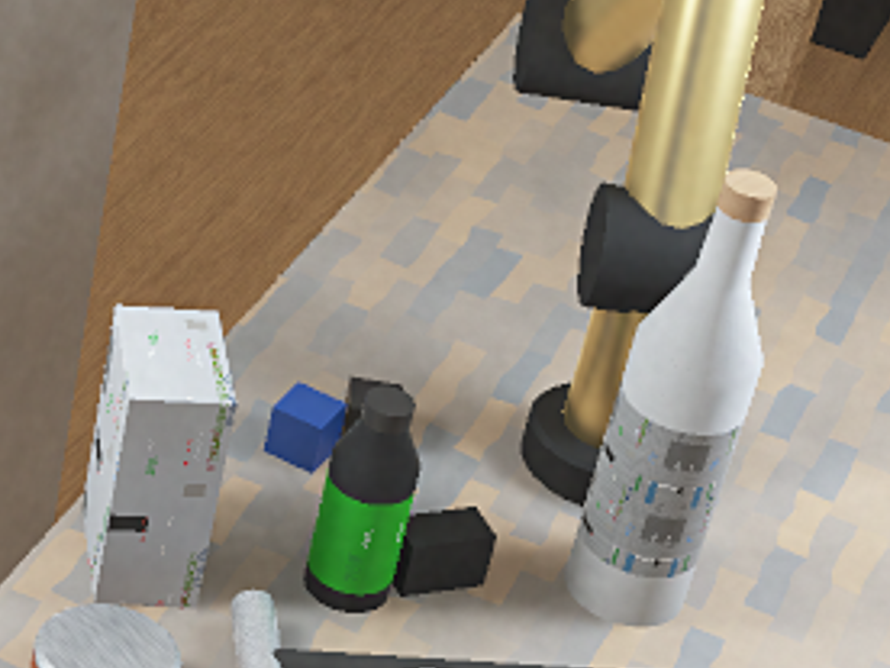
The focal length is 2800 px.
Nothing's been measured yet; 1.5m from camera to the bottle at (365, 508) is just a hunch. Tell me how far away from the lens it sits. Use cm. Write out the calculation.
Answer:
Actual size: about 5.2 cm
Endpoints: (323, 488), (407, 509)
Size in the image = sqrt((407 - 323)^2 + (509 - 488)^2) = 87 px
Depth = focal length * actual size / size in the image = 2800 * 5.2 / 87 = 167.4 cm
